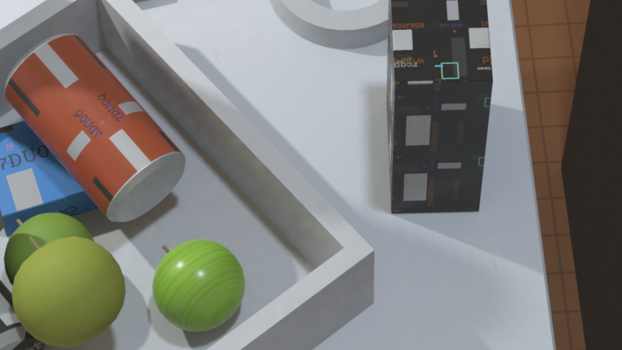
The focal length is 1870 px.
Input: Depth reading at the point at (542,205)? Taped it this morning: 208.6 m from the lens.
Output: Roughly 208.6 cm. The 208.6 m figure must have the wrong number or unit.
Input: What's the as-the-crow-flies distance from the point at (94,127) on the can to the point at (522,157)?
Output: Approximately 30.7 cm.
